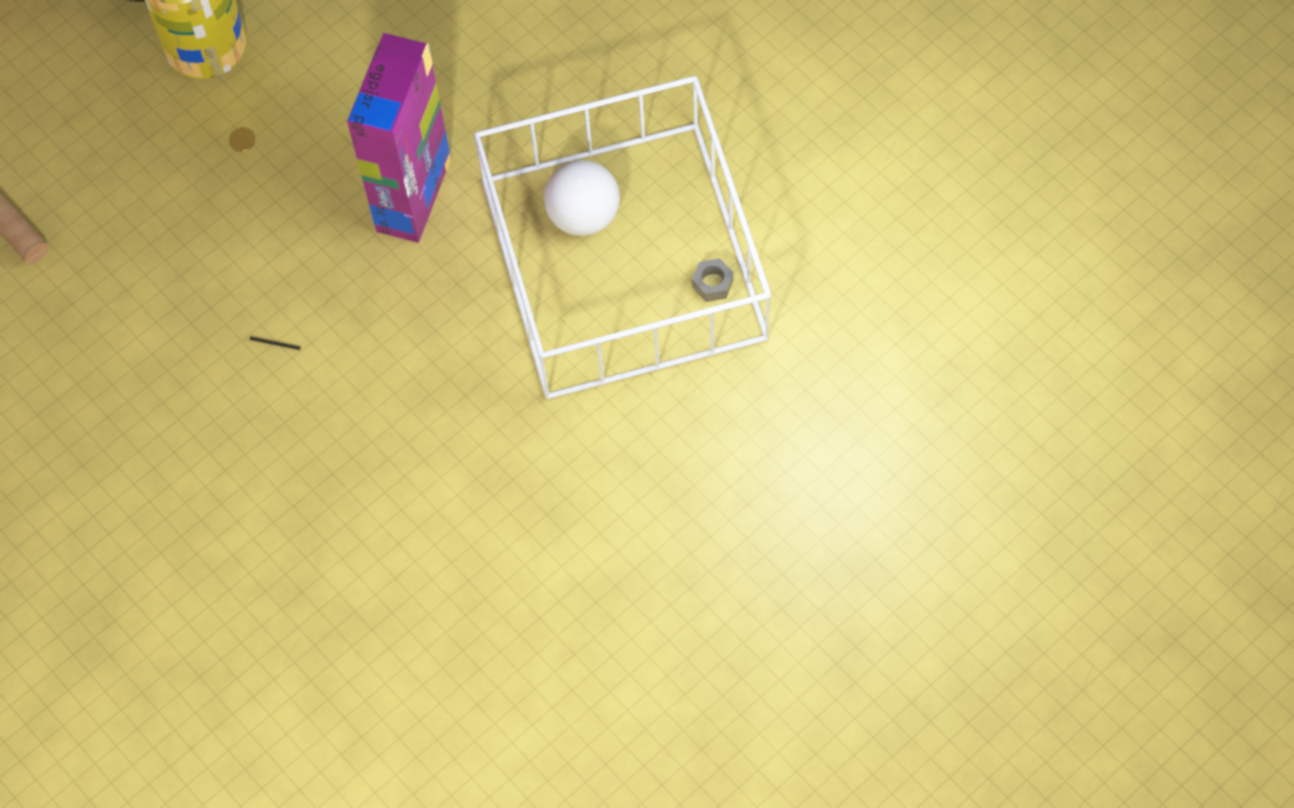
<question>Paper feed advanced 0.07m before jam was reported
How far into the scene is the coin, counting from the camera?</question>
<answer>2.35m.</answer>
